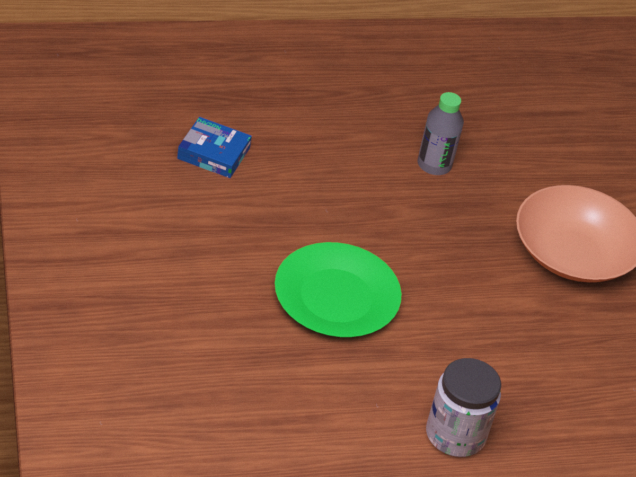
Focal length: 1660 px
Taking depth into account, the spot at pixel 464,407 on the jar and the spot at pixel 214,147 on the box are 0.59 meters apart.
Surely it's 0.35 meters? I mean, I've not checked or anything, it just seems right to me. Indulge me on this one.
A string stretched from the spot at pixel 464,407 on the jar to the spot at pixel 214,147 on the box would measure 0.59 meters.
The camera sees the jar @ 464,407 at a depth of 2.01 meters.
